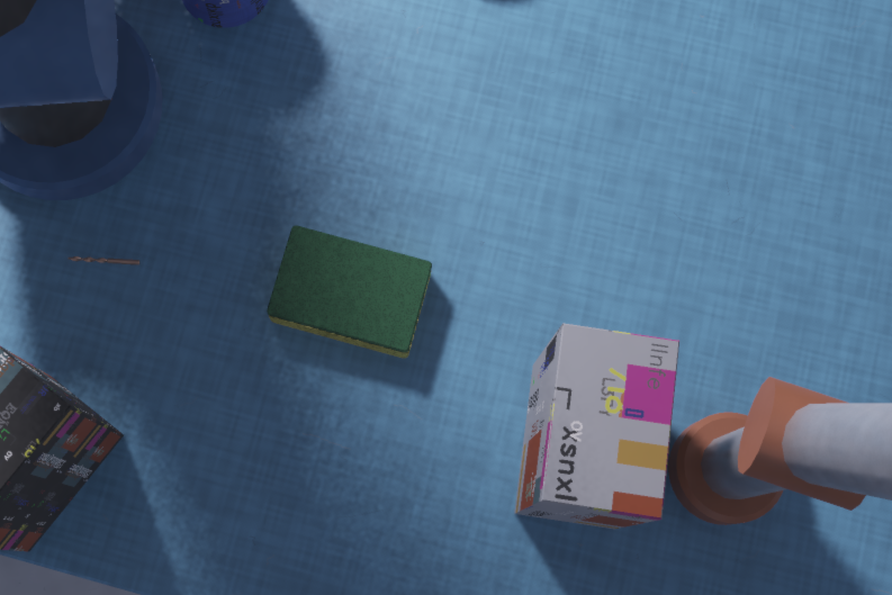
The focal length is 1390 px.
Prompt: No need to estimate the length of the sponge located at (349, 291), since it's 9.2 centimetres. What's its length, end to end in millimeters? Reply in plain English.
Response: It's 92 millimetres long.

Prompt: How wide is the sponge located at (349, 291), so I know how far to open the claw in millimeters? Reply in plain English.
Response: 63 millimetres wide.

